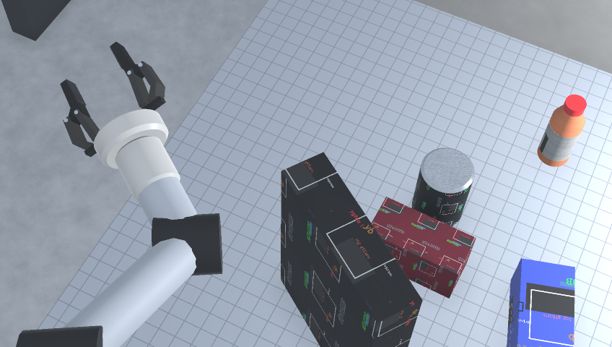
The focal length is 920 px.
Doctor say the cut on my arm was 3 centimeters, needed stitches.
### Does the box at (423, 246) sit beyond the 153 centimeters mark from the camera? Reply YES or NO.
NO

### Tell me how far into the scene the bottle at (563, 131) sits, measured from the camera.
132 centimeters

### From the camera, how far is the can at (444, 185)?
124 centimeters

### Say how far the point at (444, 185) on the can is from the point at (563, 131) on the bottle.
21 centimeters

